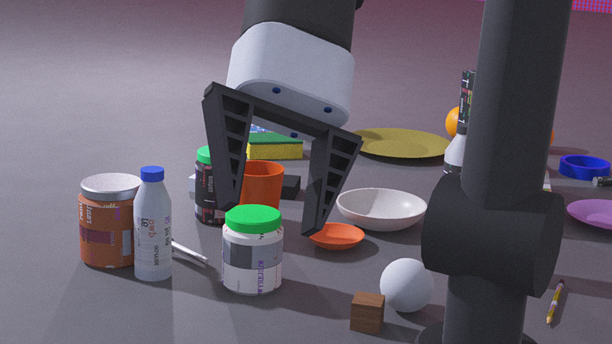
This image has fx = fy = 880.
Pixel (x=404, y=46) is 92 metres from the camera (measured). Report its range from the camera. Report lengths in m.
It looks closer to 3.059 metres, so I'd double-check that 92 metres.

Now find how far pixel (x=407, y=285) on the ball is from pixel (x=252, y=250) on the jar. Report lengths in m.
approximately 0.195 metres

